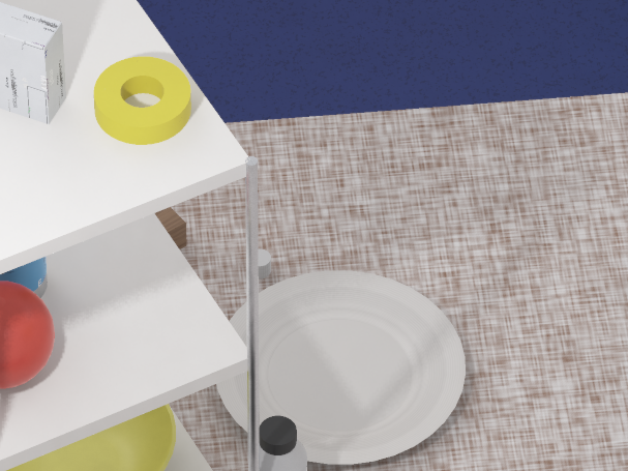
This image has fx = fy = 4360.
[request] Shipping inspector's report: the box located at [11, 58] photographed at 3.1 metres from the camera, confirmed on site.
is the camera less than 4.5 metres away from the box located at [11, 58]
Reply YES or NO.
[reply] YES
